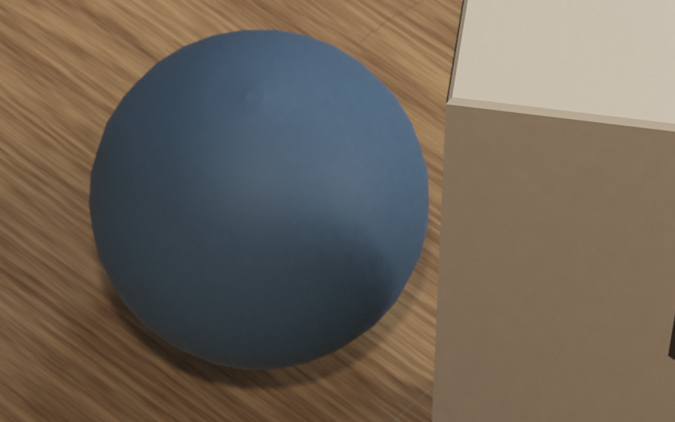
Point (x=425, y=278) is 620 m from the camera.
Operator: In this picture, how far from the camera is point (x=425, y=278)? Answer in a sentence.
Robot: It looks closer to 617 millimetres, so I'd double-check that 620 m.
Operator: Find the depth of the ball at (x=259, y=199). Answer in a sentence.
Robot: The depth is 555 millimetres.
